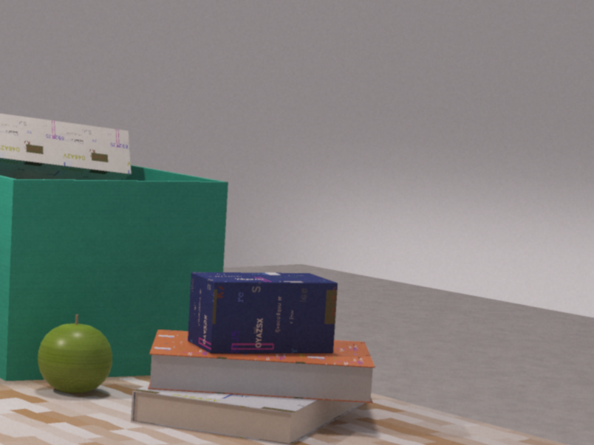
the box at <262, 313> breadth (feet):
0.3
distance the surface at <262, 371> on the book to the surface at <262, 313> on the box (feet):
0.2
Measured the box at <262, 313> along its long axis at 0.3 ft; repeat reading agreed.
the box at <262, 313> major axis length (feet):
0.3
